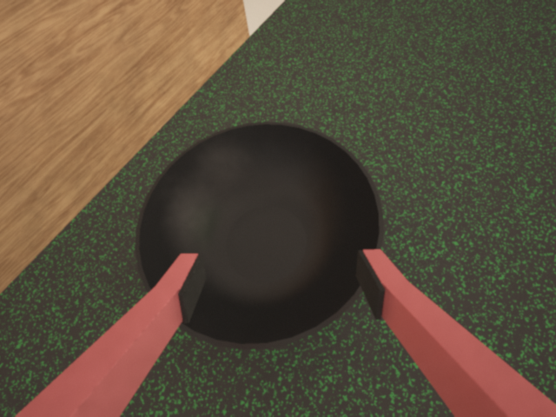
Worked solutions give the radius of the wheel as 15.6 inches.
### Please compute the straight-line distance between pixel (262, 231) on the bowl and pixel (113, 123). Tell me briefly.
Around 21.6 inches, point to point.

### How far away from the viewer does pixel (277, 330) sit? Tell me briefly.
Around 7.4 inches.

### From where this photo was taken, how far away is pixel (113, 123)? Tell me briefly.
The depth is 24.8 inches.

